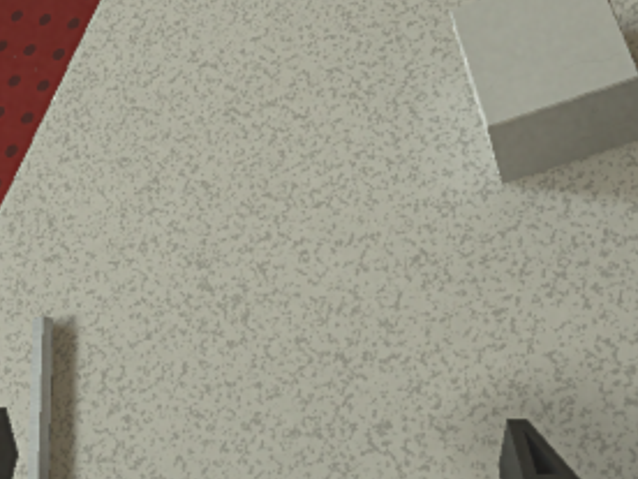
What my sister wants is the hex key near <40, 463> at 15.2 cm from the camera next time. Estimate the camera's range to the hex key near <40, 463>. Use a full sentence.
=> The camera sees the hex key near <40, 463> at a depth of 18.2 cm.
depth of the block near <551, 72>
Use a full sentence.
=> The block near <551, 72> is at a depth of 16.5 cm.
